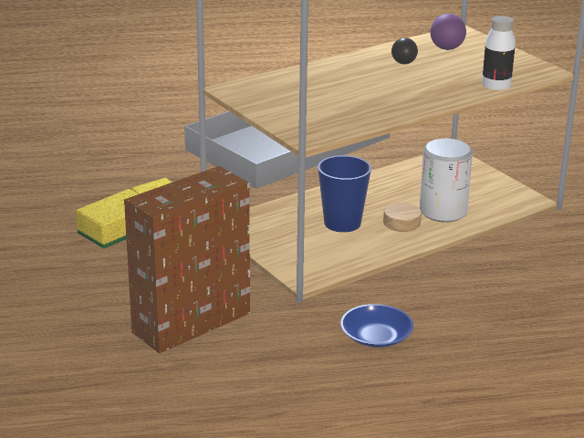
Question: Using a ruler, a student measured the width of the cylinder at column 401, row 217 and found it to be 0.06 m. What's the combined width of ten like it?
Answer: 0.6 m

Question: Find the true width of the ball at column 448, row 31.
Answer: approx. 0.06 m

